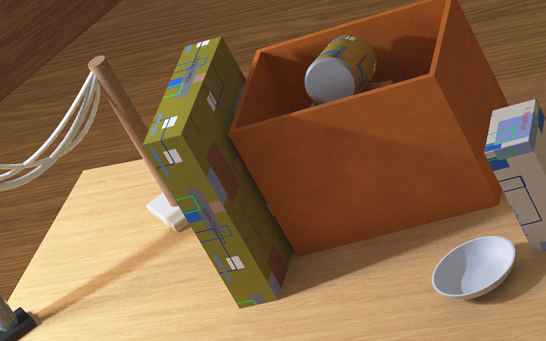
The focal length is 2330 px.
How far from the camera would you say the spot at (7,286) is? It's about 4.89 metres away.
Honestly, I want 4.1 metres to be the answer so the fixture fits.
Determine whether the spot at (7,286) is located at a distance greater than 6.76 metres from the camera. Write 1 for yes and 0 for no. 0
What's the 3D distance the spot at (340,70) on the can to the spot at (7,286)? Straight line: 1.96 metres.
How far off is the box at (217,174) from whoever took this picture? Roughly 3.07 metres.
